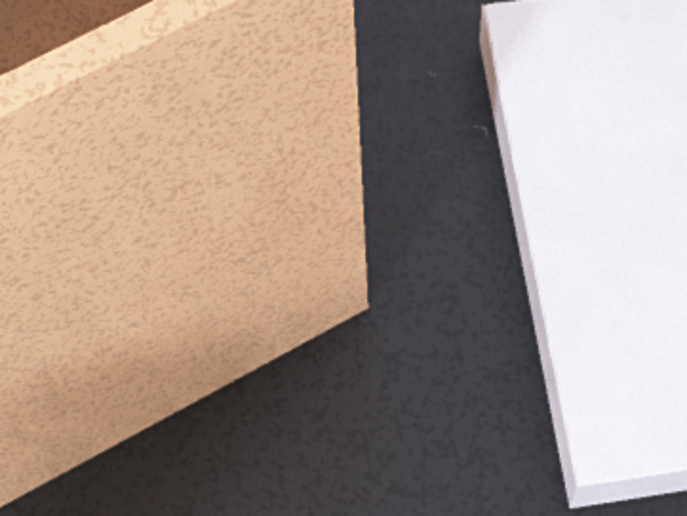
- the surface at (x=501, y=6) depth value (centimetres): 60.1
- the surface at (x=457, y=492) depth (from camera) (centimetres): 57.4
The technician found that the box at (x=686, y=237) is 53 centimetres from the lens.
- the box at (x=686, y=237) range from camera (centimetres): 53
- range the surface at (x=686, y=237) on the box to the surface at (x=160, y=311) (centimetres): 15
